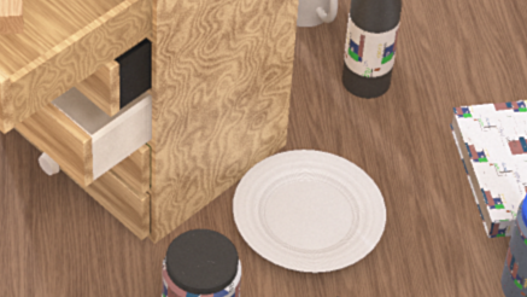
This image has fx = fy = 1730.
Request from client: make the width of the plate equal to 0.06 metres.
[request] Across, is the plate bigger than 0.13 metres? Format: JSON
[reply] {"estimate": true}
